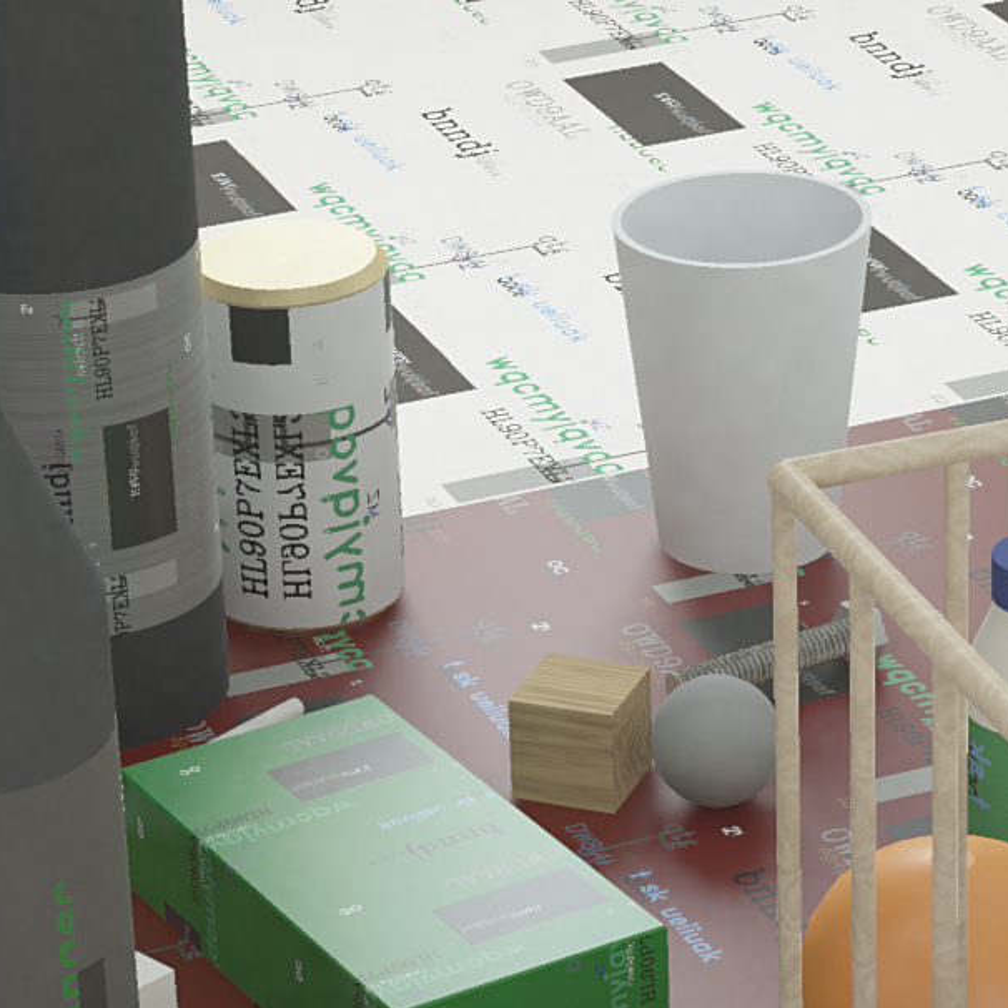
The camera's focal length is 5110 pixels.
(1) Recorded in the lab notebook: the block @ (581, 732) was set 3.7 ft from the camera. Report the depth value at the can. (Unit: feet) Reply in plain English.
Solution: It's 3.9 ft away.
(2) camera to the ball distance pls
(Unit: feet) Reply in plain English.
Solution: The camera is 3.7 ft from the ball.
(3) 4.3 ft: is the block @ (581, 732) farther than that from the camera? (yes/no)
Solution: no
